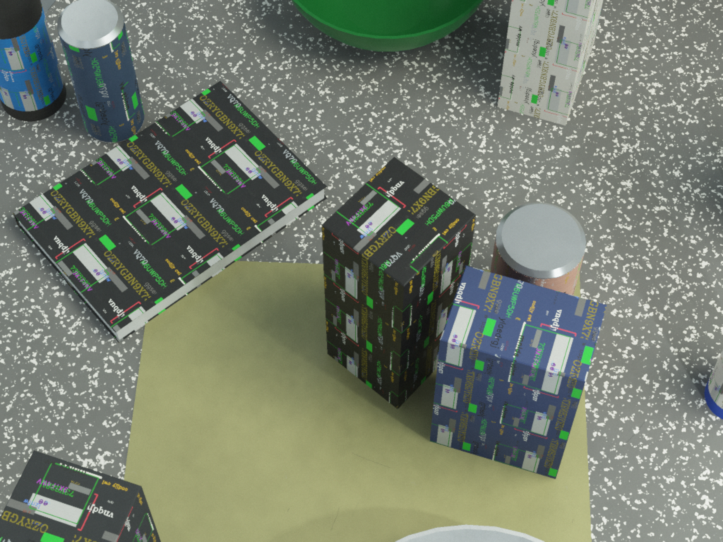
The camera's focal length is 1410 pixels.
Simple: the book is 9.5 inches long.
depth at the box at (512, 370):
40.8 inches
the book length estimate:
9.5 inches
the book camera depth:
50.7 inches
